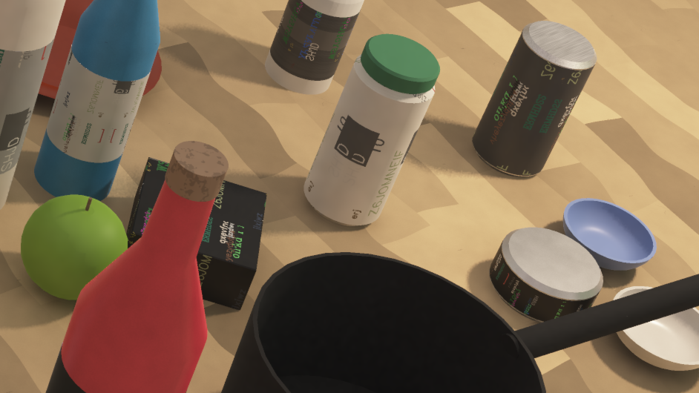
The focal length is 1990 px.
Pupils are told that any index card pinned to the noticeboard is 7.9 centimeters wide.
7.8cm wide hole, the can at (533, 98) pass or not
Yes

